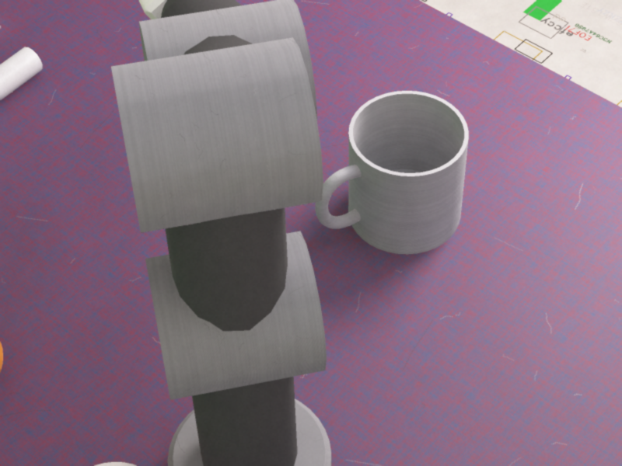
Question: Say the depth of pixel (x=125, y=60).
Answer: 1217 millimetres

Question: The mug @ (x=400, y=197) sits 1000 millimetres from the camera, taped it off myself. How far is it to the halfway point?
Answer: 500 millimetres

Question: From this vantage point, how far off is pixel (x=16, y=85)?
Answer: 1165 millimetres

